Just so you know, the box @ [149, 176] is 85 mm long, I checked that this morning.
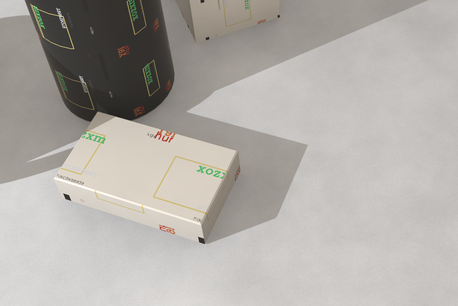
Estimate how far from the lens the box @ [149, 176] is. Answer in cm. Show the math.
Real size = 8.5 cm (as stated)
Endpoints: (73, 149), (226, 199)
Apparent size = √((226 - 73)² + (199 - 149)²) = 161 px
Focal length ≈ 760 px
Depth = focal length × real size / apparent size = 760 × 8.5 / 161 = 40.1 cm
